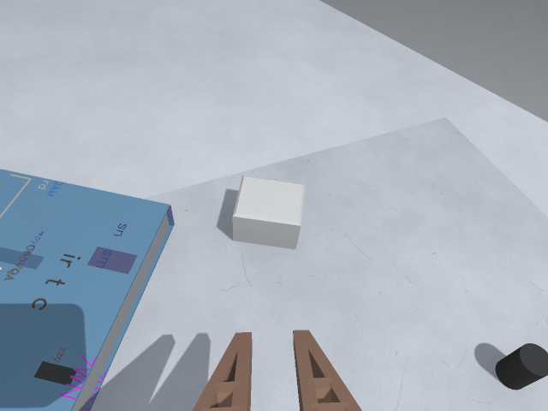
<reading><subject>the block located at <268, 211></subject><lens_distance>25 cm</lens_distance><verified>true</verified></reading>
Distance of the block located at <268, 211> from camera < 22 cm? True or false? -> False
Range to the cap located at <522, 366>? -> 21 cm
